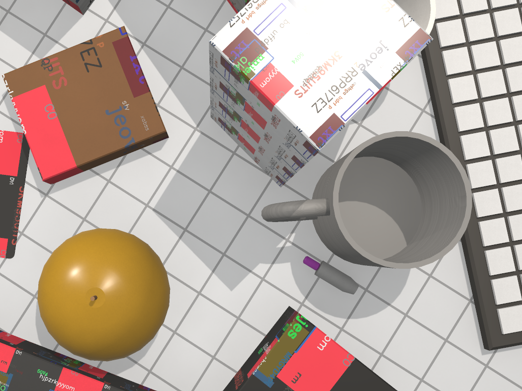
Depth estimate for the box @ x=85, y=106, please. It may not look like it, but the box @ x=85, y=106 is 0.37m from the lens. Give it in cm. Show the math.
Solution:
Distance from the camera: about 37.0 cm (given)
There's nothing to calculate: the depth is 37.0 cm.
